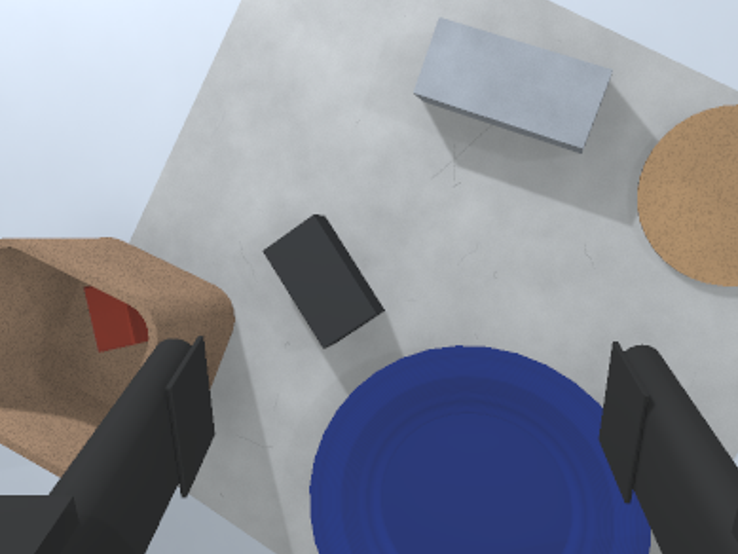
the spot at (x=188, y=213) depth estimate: 46.3 cm
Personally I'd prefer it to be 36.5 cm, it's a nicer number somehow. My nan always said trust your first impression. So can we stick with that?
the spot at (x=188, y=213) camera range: 46.3 cm
